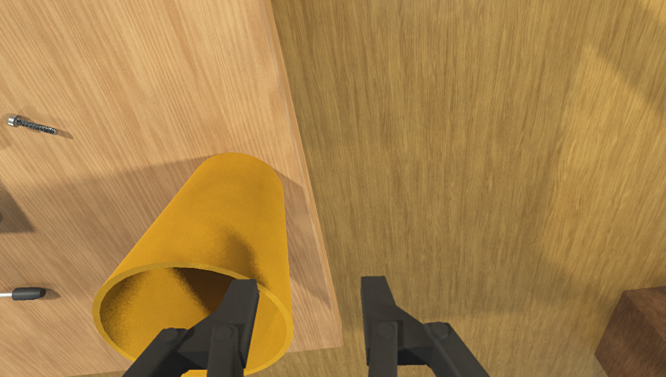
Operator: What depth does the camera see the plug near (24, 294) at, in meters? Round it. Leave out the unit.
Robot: 0.3
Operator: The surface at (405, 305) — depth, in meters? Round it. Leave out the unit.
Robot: 1.35
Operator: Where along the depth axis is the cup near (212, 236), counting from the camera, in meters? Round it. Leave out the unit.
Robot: 0.16
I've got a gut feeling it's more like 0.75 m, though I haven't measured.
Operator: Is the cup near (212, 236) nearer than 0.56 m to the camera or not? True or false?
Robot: True.
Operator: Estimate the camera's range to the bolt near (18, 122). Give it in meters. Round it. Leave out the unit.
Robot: 0.22
